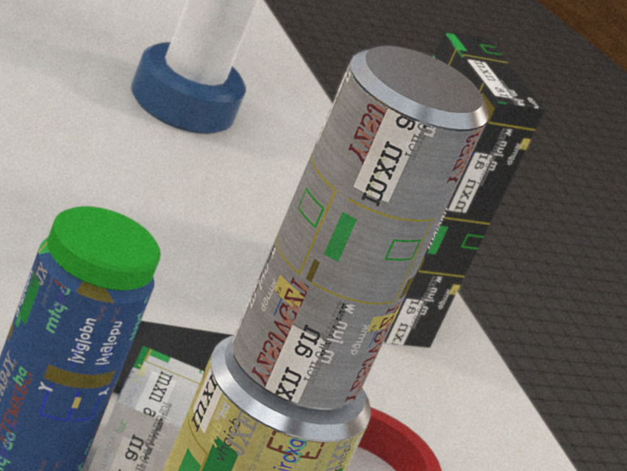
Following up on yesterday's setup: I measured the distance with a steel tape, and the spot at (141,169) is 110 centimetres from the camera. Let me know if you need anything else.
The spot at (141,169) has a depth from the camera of 110 centimetres.
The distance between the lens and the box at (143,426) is 83.6 centimetres.
